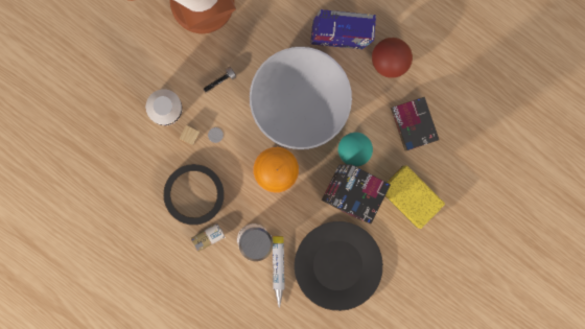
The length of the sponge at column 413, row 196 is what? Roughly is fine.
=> 9 cm
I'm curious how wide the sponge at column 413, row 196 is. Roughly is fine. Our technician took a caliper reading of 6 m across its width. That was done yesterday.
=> That 6 m doesn't fit this picture. I'd estimate 6 cm.
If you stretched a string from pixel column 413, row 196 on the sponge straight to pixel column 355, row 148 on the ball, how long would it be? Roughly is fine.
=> 12 cm
